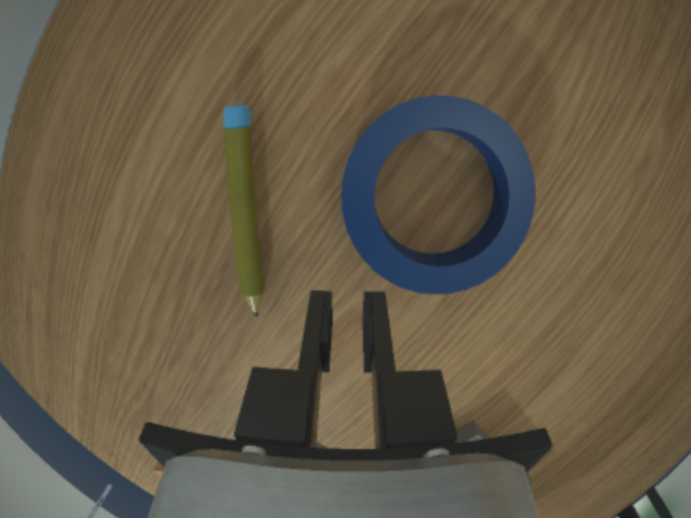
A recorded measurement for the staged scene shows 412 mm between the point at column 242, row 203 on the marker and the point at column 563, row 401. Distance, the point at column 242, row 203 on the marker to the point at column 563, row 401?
412 mm
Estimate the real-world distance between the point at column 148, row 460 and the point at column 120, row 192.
approximately 445 mm
